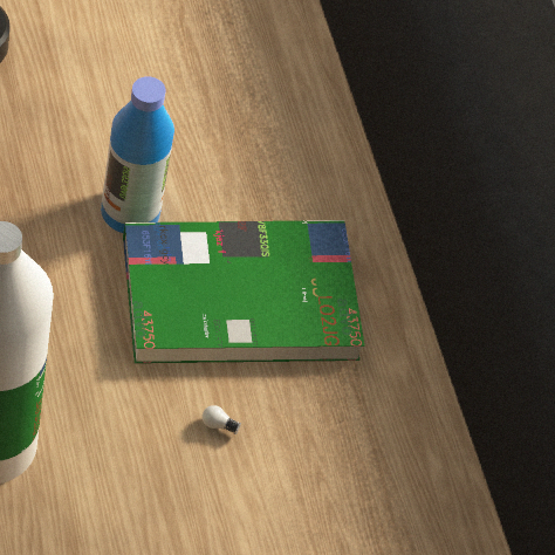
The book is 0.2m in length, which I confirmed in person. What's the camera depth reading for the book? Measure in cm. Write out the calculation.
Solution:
Real span ≈ 20.0 cm (as stated)
Edges: (127, 293), (354, 290)
Span in pixels = sqrt((354 - 127)^2 + (293 - 290)^2) = 227 px
Focal length ≈ 2220 px
Distance from the camera = focal length * real span / span in pixels = 2220 * 20.0 / 227 = 195.6 cm
